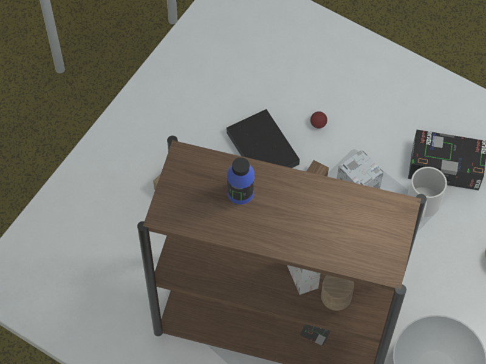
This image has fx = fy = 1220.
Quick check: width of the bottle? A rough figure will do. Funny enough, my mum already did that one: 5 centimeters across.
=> 5 centimeters.
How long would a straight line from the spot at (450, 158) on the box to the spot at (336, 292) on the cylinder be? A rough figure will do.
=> ~64 centimeters.
